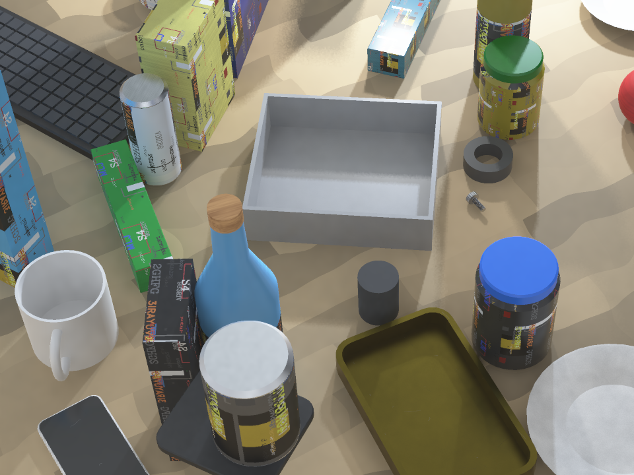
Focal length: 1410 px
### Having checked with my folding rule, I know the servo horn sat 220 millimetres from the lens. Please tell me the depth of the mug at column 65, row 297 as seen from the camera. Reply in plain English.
1502 millimetres, roughly.

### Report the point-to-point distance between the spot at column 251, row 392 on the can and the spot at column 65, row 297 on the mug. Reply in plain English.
That's roughly 477 millimetres.

